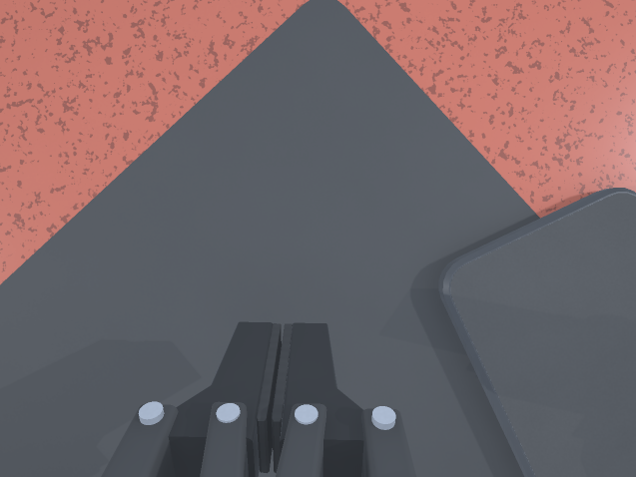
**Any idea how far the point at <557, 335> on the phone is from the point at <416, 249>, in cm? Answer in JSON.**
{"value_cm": 5.3}

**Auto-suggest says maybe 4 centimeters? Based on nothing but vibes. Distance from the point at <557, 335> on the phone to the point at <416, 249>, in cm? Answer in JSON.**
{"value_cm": 5.3}

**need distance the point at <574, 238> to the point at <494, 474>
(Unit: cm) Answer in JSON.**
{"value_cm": 8.5}

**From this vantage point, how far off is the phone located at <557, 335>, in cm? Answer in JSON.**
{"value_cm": 14.8}

